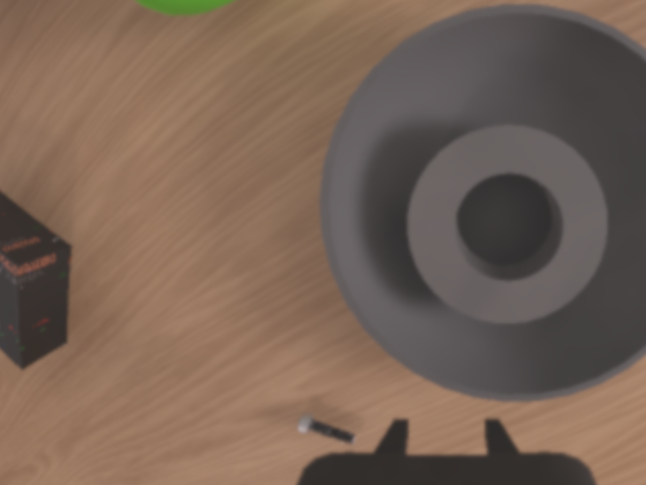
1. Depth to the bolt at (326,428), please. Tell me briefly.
It's 173 mm away.
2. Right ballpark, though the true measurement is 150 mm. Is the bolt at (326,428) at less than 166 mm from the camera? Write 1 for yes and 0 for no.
1
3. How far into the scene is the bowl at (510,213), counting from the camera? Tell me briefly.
The depth is 117 mm.
